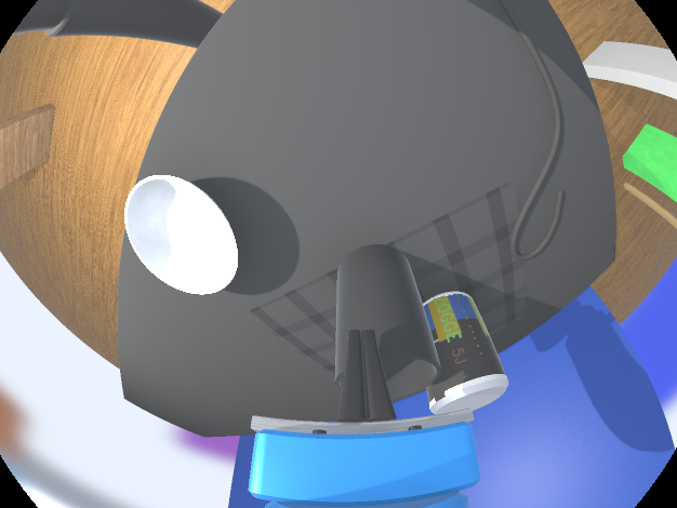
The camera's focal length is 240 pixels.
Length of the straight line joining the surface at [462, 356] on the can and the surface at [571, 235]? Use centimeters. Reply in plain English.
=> 19.6 centimetres
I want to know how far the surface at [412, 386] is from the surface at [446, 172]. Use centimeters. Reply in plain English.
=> Somewhere around 15.7 centimetres.
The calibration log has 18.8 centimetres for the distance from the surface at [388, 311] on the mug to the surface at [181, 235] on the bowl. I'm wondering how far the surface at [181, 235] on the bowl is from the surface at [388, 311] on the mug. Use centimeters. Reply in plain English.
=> It's 18.8 centimetres, as stated.
